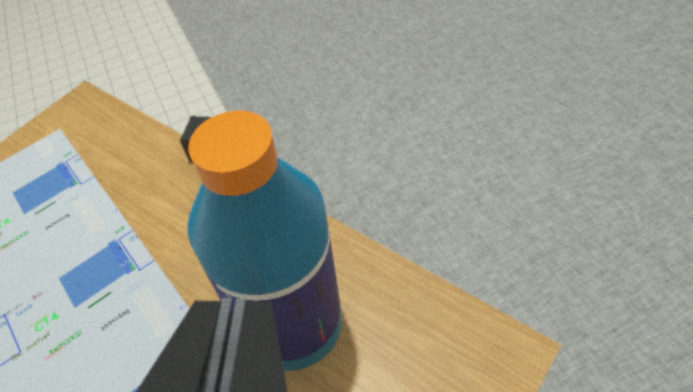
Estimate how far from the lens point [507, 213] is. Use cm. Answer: 114.4cm
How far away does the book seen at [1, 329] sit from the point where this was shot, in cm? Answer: 26.4cm
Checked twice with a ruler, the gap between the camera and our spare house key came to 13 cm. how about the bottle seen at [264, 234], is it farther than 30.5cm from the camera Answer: nope
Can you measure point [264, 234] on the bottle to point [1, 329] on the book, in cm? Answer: 18.3cm
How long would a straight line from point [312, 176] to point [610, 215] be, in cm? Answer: 63.1cm
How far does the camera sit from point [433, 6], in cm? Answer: 162.4cm
